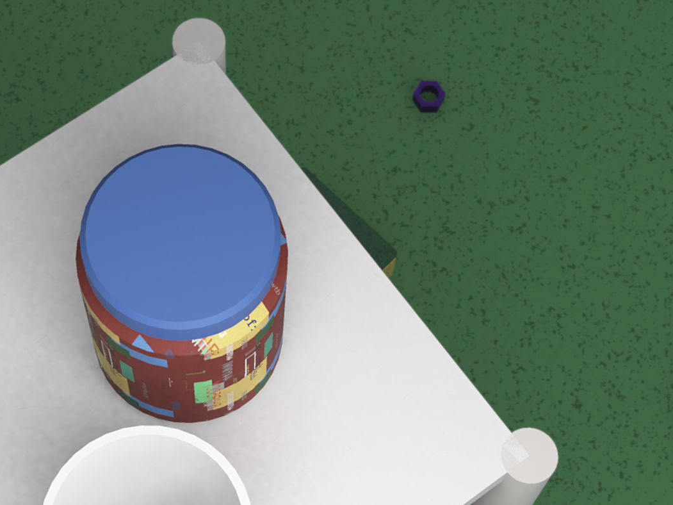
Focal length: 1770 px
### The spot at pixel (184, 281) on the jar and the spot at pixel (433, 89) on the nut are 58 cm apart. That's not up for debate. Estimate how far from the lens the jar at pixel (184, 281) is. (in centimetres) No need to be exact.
Approximately 51 cm

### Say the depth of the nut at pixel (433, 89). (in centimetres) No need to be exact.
Approximately 107 cm

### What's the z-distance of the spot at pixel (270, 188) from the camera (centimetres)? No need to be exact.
Approximately 63 cm

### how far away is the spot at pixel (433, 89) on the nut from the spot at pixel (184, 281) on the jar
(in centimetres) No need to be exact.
58 cm

